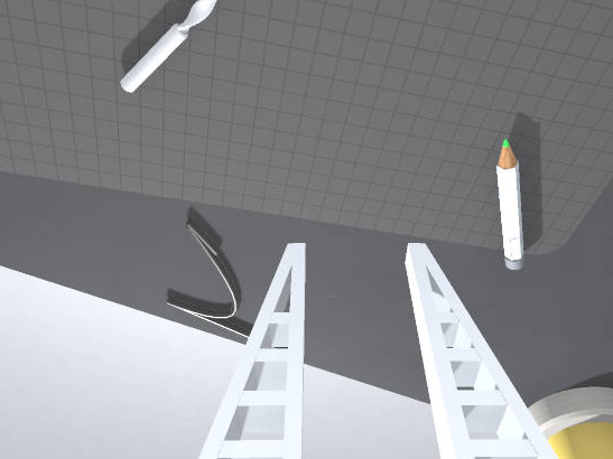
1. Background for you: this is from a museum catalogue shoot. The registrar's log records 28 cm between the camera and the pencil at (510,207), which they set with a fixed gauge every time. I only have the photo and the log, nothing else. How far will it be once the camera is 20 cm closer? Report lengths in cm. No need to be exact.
8 cm
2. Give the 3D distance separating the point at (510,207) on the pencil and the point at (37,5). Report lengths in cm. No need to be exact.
24 cm
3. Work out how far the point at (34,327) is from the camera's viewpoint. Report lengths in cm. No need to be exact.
186 cm
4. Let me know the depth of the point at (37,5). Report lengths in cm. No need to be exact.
22 cm
